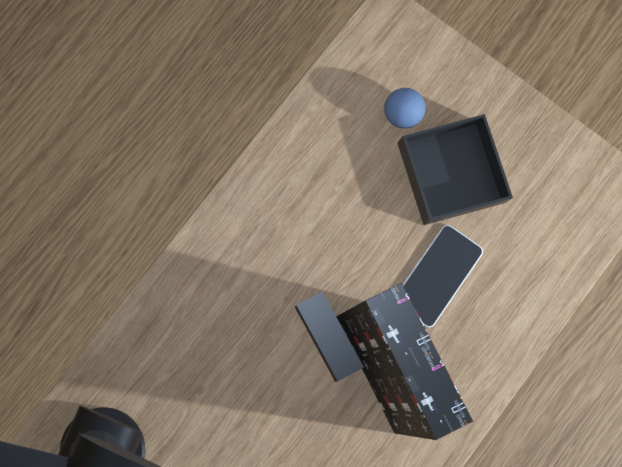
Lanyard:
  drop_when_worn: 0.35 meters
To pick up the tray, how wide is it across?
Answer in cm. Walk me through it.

Depth ≈ 172.3 cm
Endpoints: (410, 183), (498, 155)
Span in the image = √((498 - 410)² + (183 - 155)²) = 92 px
Focal length ≈ 1060 px
True span = depth · span in the image / focal length = 172.3 · 92 / 1060 = 15.0 cm
